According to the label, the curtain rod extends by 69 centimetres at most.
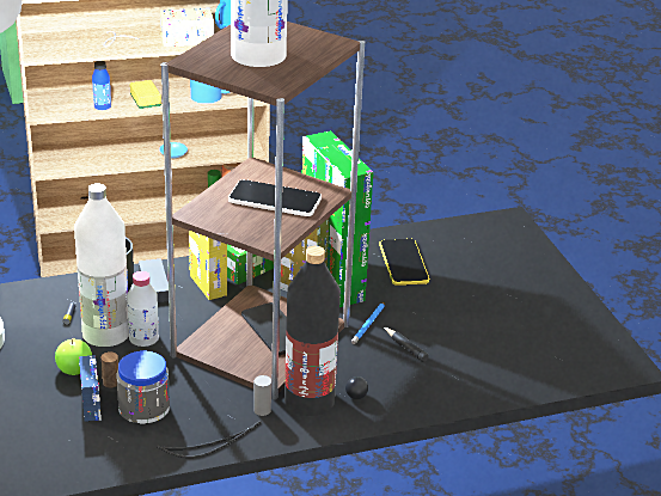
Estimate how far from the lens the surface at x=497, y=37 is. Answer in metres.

about 5.23 metres

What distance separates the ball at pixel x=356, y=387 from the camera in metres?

about 2.37 metres

